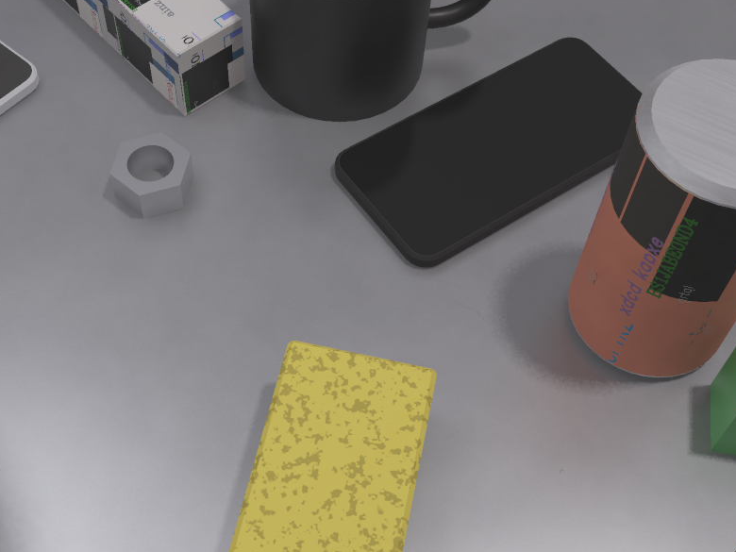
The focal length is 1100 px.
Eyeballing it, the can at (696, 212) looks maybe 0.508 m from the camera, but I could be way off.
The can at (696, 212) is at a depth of 0.364 m.
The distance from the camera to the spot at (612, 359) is 0.45 m.
